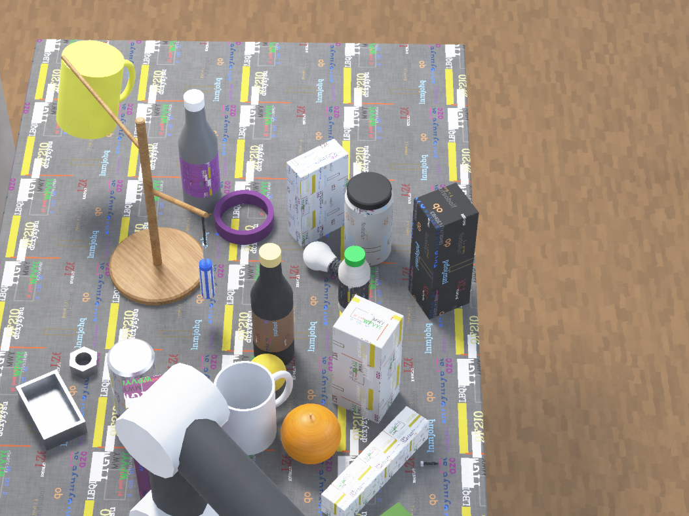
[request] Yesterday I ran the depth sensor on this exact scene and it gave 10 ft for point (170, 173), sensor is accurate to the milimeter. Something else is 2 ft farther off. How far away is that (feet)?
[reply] 12 ft
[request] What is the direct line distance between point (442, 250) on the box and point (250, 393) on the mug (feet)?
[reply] about 1.3 ft
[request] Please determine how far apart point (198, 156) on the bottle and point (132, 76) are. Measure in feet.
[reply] about 0.6 ft
